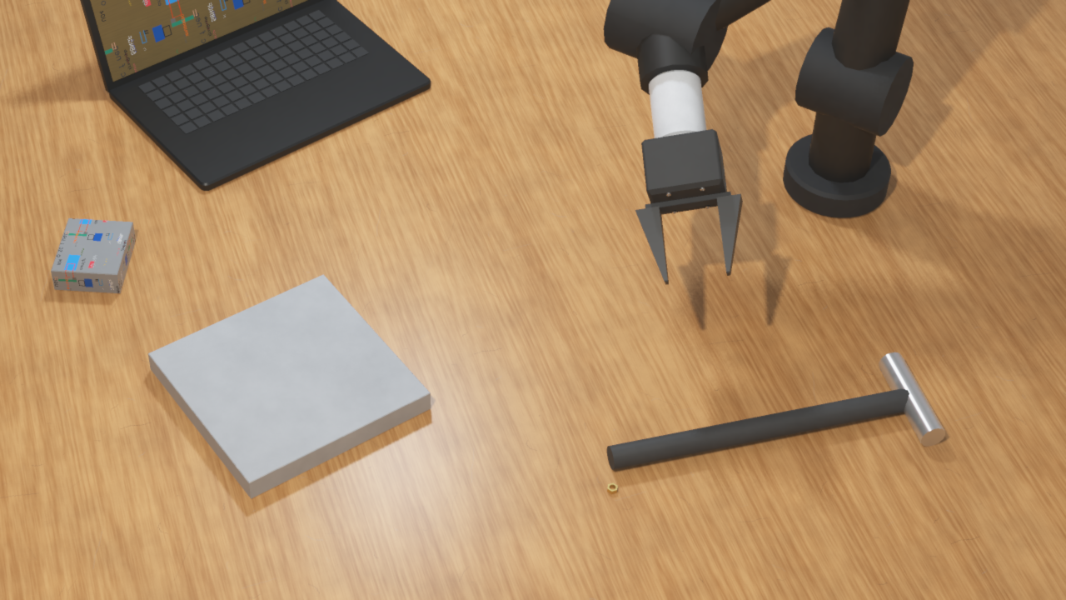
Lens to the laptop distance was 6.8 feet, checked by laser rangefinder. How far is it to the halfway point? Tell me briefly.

It works out to 3.4 feet.

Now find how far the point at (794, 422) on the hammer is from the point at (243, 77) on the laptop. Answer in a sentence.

Measured in 3D, the distance from the point at (243, 77) on the laptop to the point at (794, 422) on the hammer is 2.4 feet.

